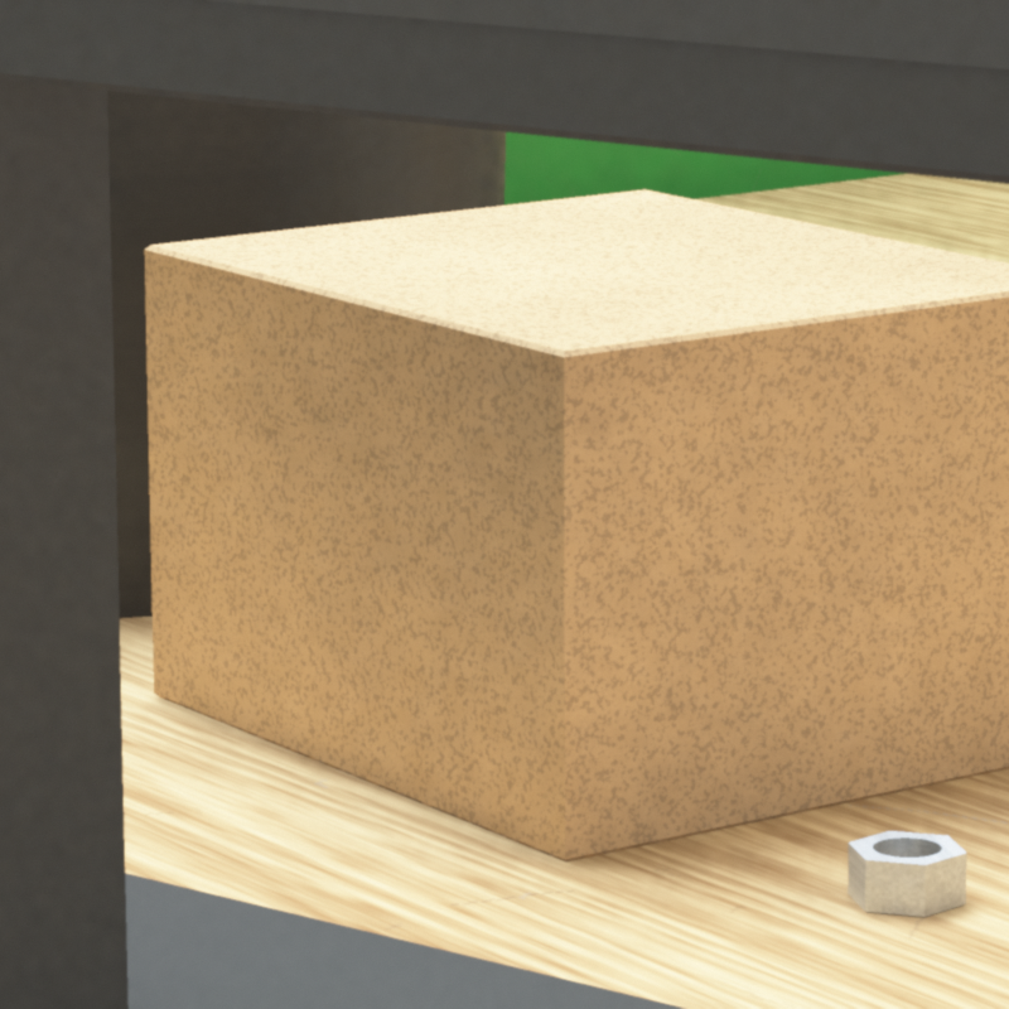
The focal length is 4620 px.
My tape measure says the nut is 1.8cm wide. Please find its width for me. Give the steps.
Real size: about 1.8 cm, as given
No estimate is needed, so the answer is 1.8 cm.
